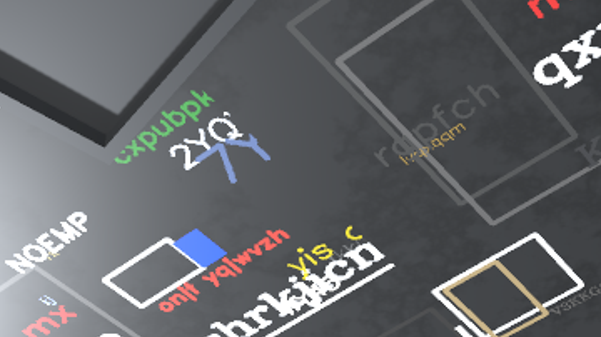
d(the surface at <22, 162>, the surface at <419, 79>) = 15.2 cm
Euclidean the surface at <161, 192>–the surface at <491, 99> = 13.3 cm
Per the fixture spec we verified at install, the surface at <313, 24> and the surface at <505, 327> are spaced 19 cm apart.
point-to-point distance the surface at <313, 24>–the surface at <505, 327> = 19 cm
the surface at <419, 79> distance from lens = 39.4 cm
